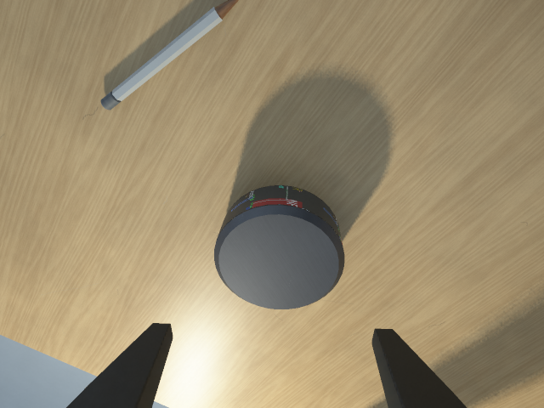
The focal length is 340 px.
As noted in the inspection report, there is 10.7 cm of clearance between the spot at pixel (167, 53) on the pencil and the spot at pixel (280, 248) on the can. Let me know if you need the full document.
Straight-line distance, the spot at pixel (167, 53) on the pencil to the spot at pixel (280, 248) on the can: 10.7 cm.
